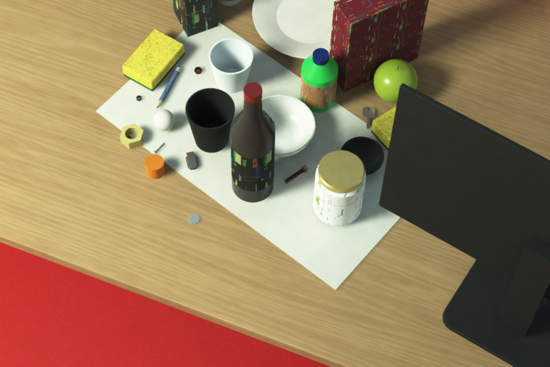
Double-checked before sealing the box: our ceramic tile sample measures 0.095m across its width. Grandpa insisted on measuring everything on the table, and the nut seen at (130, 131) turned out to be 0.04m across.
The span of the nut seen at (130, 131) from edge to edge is 0.04m.
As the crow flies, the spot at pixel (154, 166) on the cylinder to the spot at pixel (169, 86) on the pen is 0.17m.
